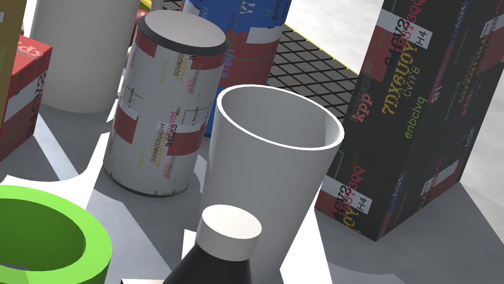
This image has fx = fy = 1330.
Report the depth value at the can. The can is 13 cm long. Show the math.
Physical size ≈ 13.0 cm (given)
Edge pixels: (137, 194), (189, 13)
Apparent size = √((189 - 137)² + (194 - 13)²) = 188 px
Depth = focal length × physical size / apparent size = 1330 × 13.0 / 188 = 92.0 cm
